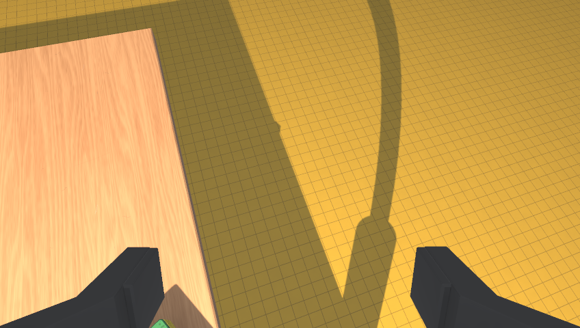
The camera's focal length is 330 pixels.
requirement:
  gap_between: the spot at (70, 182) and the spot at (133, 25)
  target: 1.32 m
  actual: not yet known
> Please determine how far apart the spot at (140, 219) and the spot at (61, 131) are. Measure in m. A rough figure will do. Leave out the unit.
0.19
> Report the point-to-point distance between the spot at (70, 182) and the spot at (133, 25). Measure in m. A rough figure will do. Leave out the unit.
1.31
